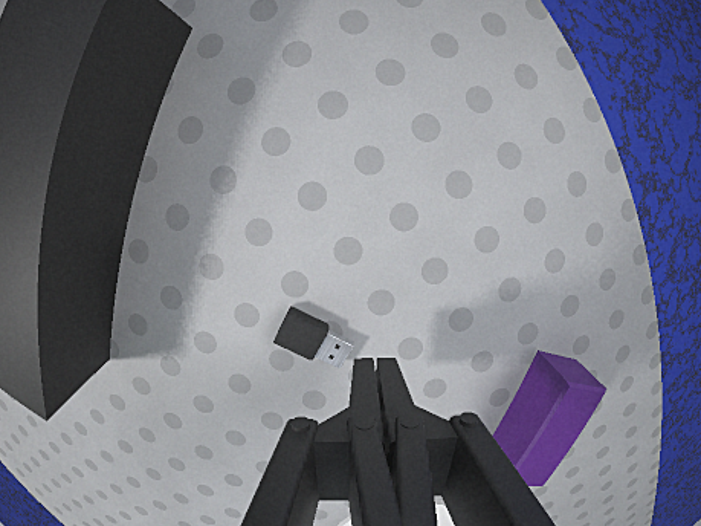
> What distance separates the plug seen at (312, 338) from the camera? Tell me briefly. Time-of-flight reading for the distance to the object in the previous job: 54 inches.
Maybe 5.3 inches.
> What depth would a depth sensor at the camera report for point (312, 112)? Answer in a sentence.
Point (312, 112) sits about 4.8 inches away.
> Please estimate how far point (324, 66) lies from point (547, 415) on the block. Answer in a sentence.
My estimate is 6.4 inches.
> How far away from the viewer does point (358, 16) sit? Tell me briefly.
Maybe 4.5 inches.
